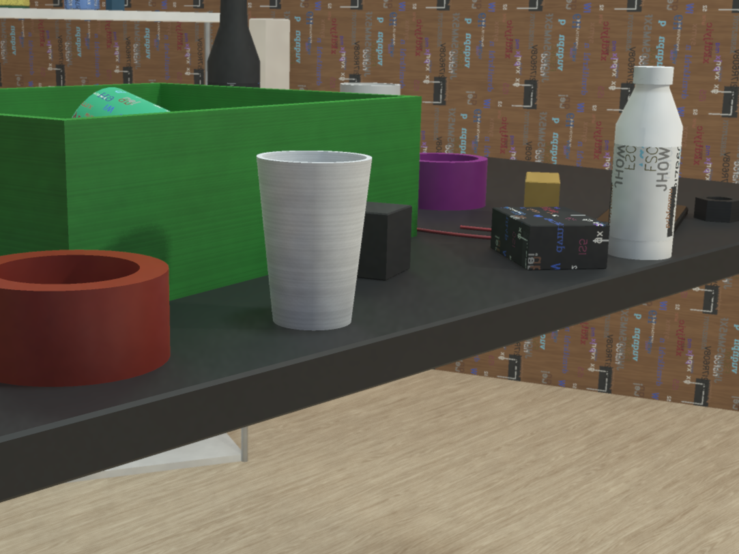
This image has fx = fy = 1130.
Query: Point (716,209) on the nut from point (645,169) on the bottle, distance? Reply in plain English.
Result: Roughly 24.3 centimetres.
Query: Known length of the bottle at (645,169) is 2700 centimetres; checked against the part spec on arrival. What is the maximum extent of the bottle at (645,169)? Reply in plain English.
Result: That 2700 centimetres doesn't fit this picture. I'd estimate 15 centimetres.
